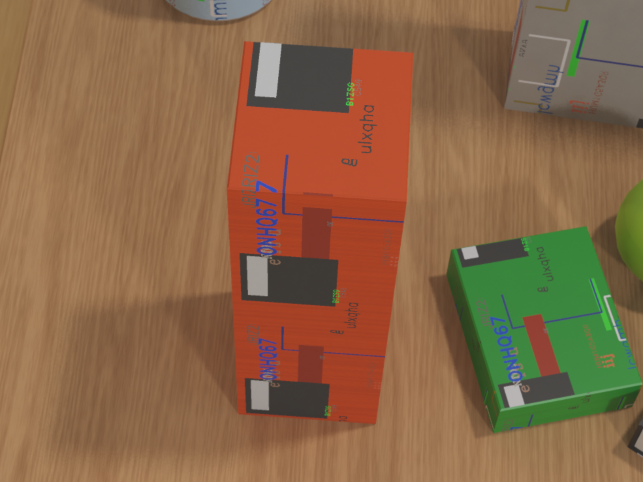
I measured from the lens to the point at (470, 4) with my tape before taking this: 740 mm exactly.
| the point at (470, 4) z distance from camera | 740 mm |
